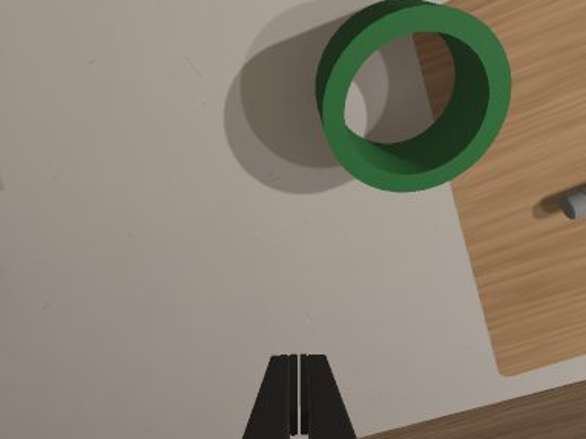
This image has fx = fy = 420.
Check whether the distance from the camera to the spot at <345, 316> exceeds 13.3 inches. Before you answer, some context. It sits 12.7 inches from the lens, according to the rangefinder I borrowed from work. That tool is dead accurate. No
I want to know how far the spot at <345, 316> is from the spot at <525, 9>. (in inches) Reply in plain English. Measured point to point, the spot at <345, 316> and the spot at <525, 9> are 9.1 inches apart.
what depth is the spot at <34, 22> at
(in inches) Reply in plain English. The spot at <34, 22> is at a depth of 8.2 inches.
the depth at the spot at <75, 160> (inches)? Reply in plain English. The depth of the spot at <75, 160> is 9.8 inches.
